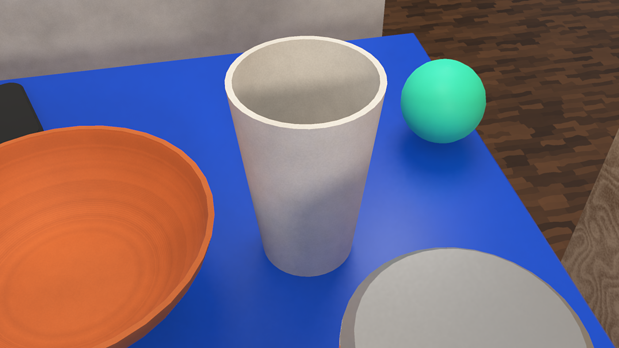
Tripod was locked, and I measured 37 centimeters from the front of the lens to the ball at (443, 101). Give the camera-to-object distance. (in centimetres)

37 centimeters

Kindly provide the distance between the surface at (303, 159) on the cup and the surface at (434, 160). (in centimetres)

approximately 16 centimeters

